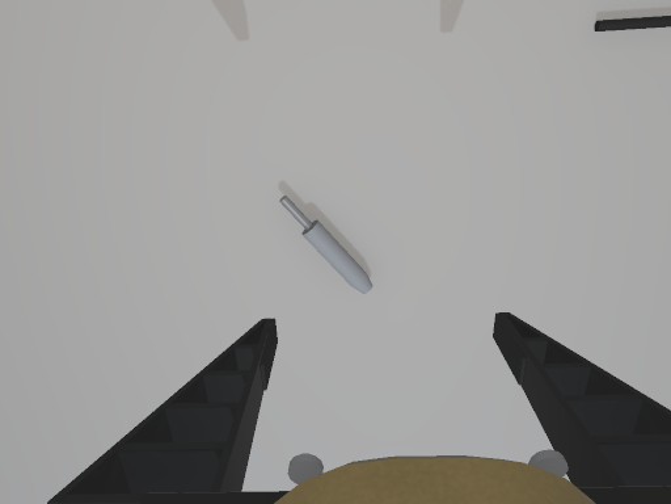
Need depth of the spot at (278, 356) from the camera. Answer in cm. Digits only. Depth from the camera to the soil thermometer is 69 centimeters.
23
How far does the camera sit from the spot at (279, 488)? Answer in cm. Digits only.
28
